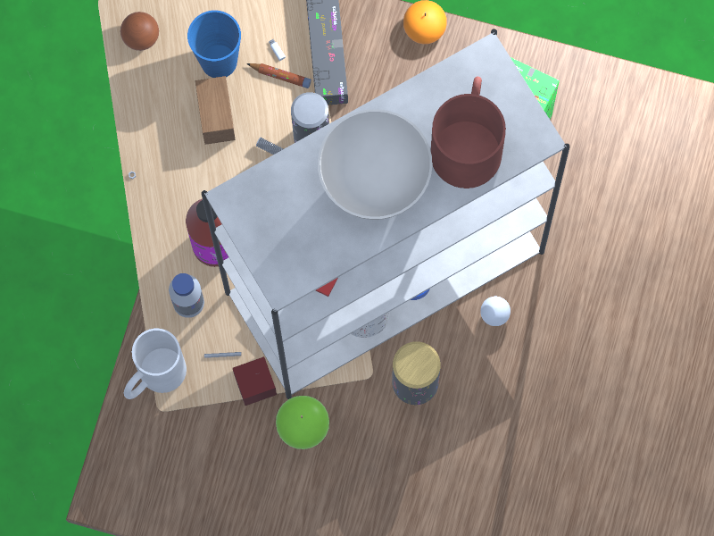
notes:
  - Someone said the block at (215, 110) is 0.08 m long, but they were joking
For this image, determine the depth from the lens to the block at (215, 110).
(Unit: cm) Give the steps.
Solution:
Actual span ≈ 9.2 cm
Opposite edges: (210, 79), (219, 142)
Span in the image = √((219 - 210)² + (142 - 79)²) = 64 px
Focal length ≈ 2520 px
Distance = focal length · actual span / span in the image = 2520 · 9.2 / 64 = 362.2 cm
